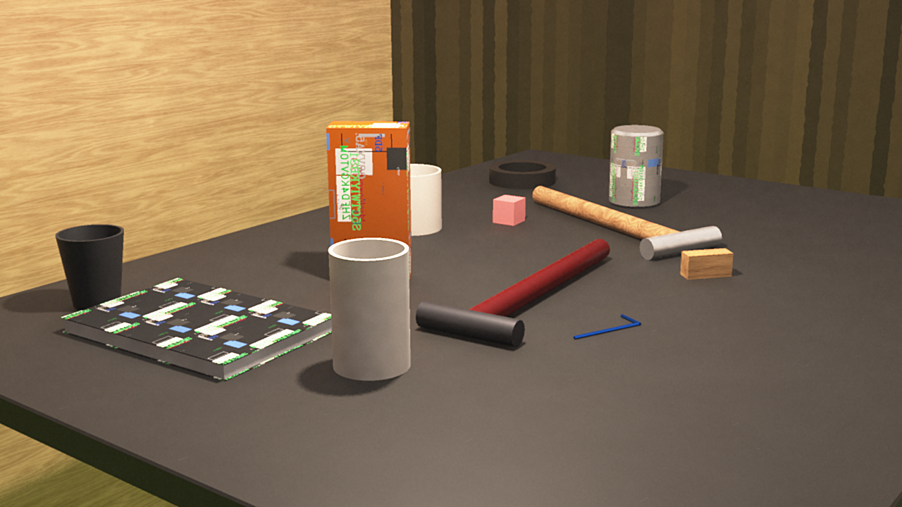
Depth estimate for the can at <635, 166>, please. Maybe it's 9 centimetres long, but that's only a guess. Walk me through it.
Actual size ≈ 11.7 cm
Opposite edges: (633, 207), (637, 125)
Size in pixels = sqrt((637 - 633)^2 + (207 - 125)^2) = 82 px
Focal length ≈ 1110 px
Distance from the camera = focal length * actual size / size in pixels = 1110 * 11.7 / 82 = 158.4 cm
